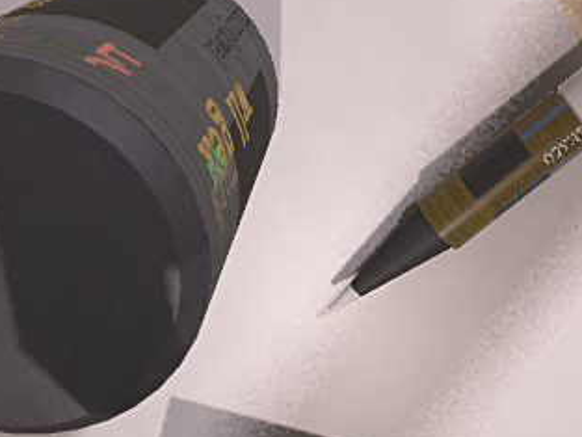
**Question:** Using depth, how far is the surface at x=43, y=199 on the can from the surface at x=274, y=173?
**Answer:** The 3D distance between the surface at x=43, y=199 on the can and the surface at x=274, y=173 comes to 12.9 centimetres.

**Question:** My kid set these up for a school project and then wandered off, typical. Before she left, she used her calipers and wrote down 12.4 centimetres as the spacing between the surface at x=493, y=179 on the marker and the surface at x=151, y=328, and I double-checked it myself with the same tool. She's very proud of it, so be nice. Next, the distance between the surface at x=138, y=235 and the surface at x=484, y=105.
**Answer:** Straight-line distance, the surface at x=138, y=235 to the surface at x=484, y=105: 13.8 centimetres.

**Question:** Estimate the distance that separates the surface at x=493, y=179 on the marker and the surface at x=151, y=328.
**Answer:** The surface at x=493, y=179 on the marker and the surface at x=151, y=328 are 12.4 centimetres apart.

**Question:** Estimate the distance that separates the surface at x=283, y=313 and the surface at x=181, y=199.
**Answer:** As the crow flies, the surface at x=283, y=313 to the surface at x=181, y=199 is 14.2 centimetres.

